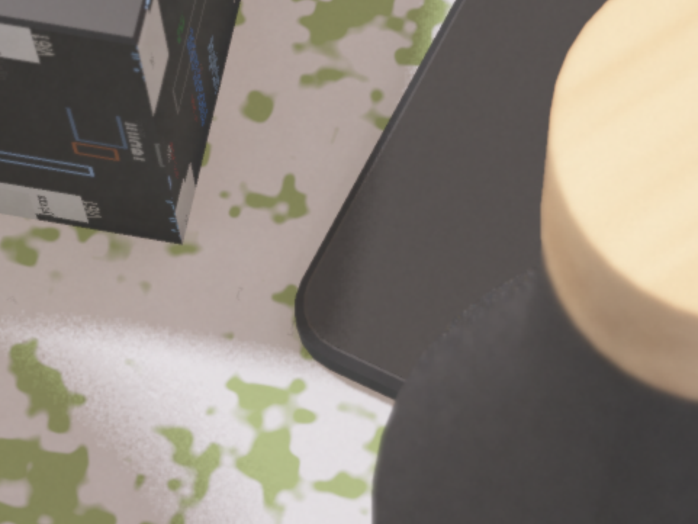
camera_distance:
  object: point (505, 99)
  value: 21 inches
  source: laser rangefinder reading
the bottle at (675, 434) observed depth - 10 inches
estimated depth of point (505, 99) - 21 inches
